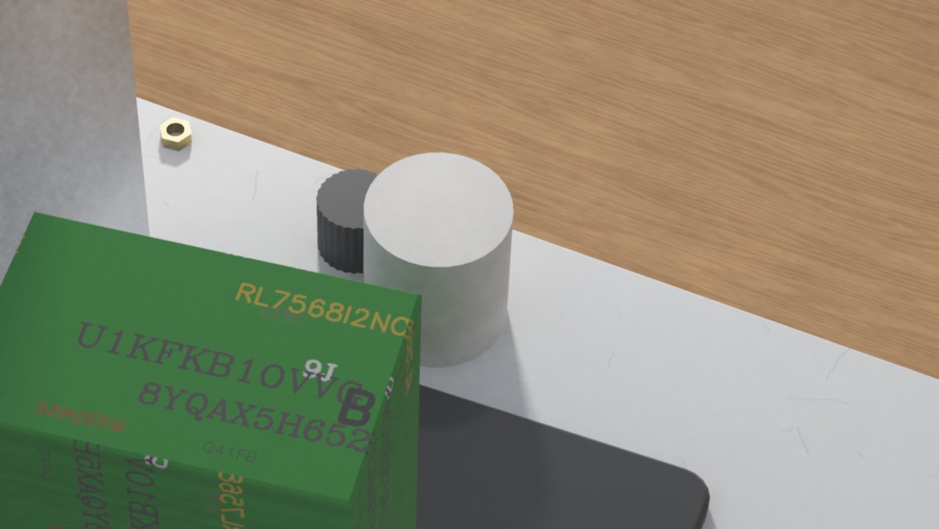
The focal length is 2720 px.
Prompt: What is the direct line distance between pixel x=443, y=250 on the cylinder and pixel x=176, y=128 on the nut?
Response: 13.4 centimeters

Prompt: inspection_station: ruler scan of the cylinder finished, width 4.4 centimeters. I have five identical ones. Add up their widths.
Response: 22 centimeters

